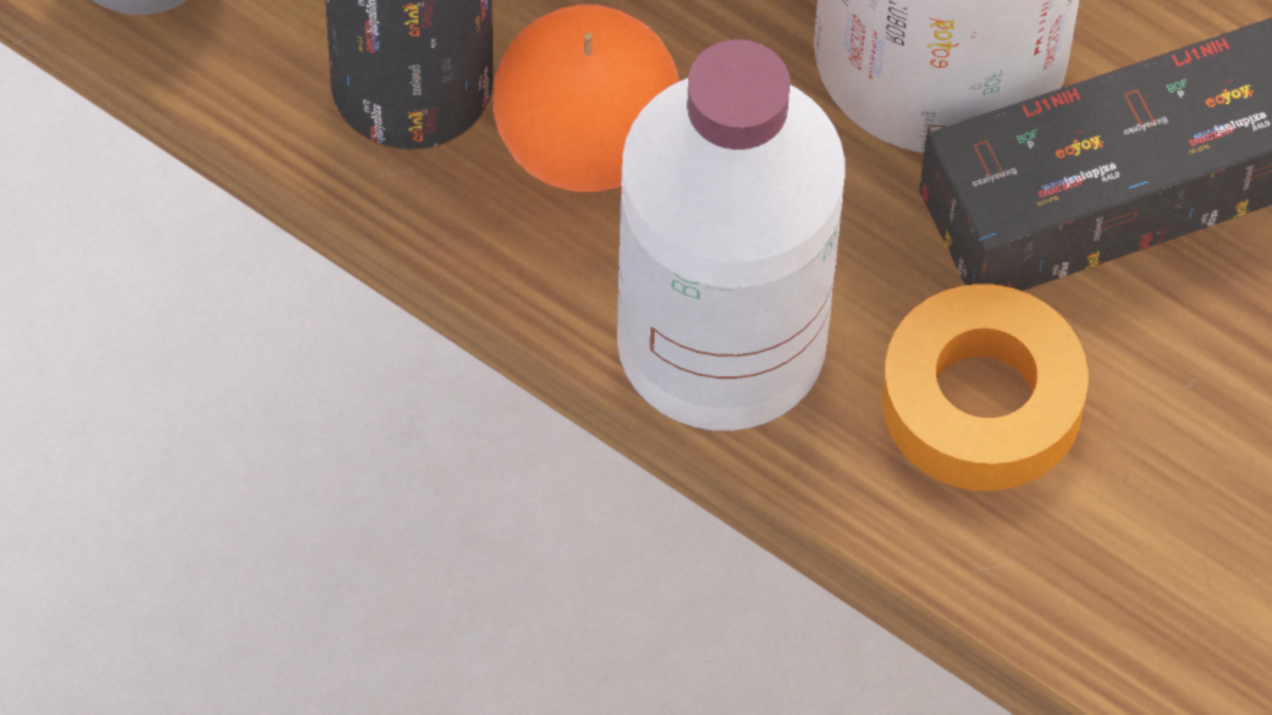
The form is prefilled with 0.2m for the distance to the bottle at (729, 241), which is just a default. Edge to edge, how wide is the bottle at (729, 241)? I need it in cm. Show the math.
Distance from the camera ≈ 154.6 cm
Edge pixels: (620, 228), (836, 241)
Apparent size = √((836 − 620)² + (241 − 228)²) = 216 px
Focal length ≈ 5150 px
True size = distance from the camera × apparent size ÷ focal length = 154.6 × 216 ÷ 5150 = 6.5 cm
